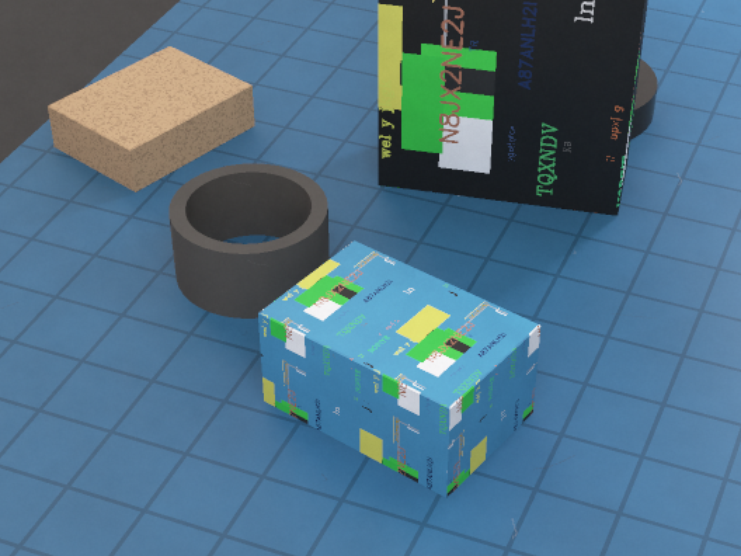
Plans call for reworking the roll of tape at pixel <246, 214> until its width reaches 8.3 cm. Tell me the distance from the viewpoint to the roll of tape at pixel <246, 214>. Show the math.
Actual size ≈ 9.1 cm
Opposite edges: (173, 247), (327, 234)
Apparent size = √((327 − 173)² + (247 − 234)²) = 155 px
Focal length ≈ 1500 px
Distance from the camera = focal length × actual size ÷ apparent size = 1500 × 9.1 ÷ 155 = 88.1 cm
